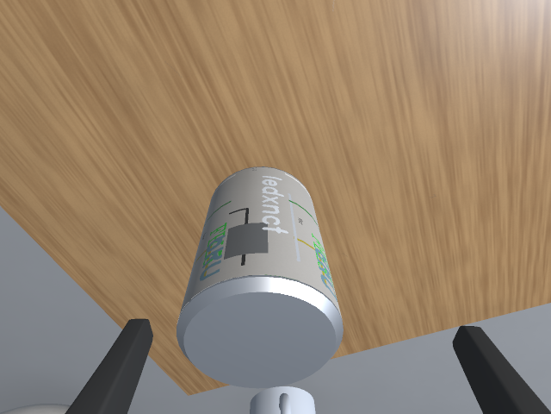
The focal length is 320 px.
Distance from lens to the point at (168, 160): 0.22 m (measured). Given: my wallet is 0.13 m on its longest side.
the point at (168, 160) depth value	0.22 m.
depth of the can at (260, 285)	0.129 m.
